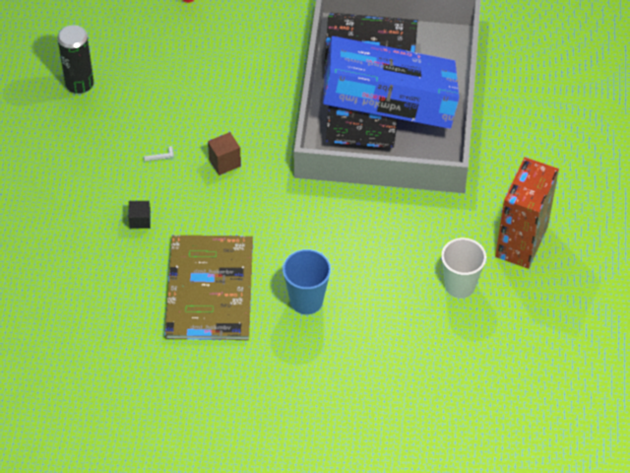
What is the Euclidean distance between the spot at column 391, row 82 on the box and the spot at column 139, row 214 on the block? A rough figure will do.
0.5 metres
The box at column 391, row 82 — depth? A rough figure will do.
3.1 metres
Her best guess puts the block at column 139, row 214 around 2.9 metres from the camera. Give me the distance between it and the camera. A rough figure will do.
3.1 metres
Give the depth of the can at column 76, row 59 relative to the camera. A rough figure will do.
3.2 metres
